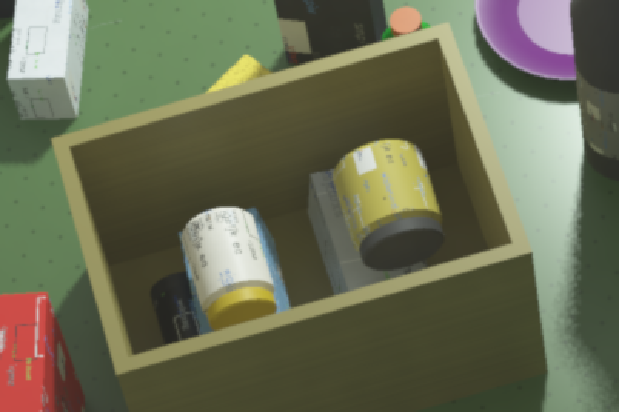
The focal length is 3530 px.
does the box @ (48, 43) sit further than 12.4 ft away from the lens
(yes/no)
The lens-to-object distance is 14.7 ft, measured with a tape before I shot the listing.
yes
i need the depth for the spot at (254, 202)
roughly 14.3 ft
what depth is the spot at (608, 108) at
roughly 13.9 ft
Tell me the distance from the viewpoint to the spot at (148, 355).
roughly 13.1 ft
